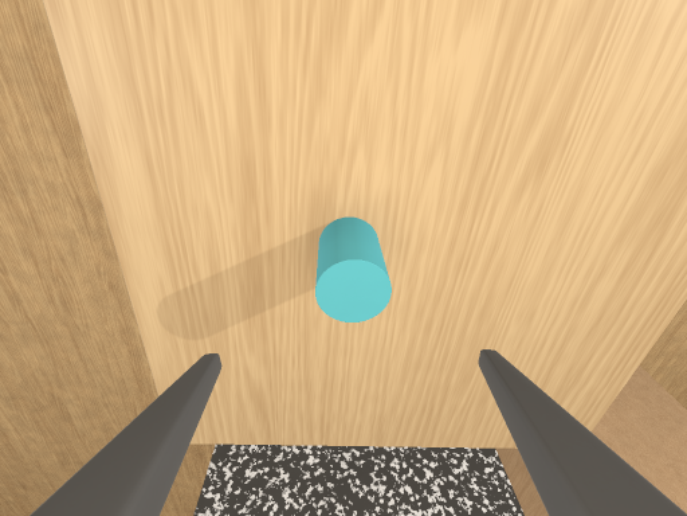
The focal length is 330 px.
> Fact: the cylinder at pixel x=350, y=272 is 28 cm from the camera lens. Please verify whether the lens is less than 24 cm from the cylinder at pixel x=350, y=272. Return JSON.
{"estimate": false}
